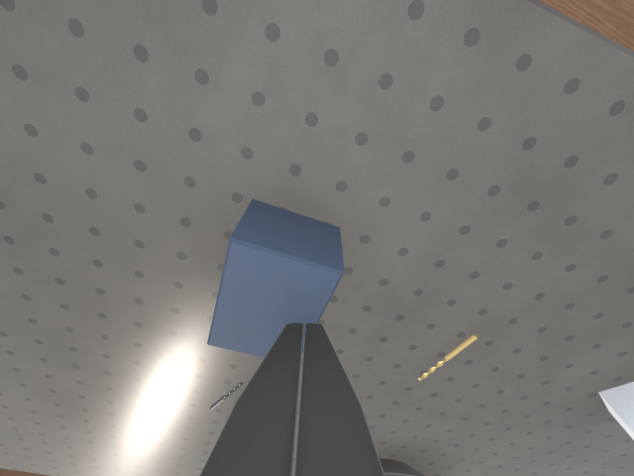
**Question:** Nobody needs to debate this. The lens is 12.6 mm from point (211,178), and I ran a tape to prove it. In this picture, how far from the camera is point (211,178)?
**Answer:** 12.6 mm can't be right. It looks like about 12.6 centimetres.

